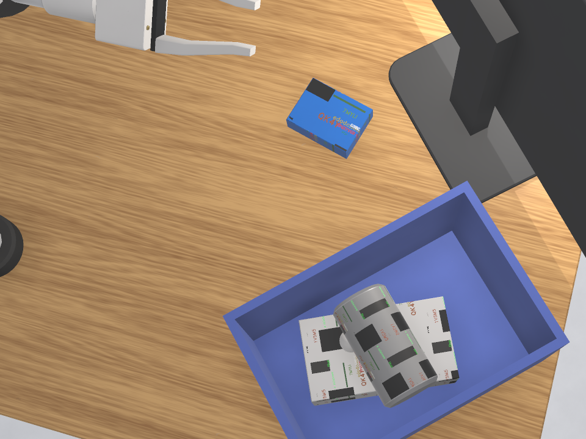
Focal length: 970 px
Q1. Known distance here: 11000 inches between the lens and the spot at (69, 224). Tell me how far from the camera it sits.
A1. It looks closer to 48.9 inches, so I'd double-check that 11000 inches.

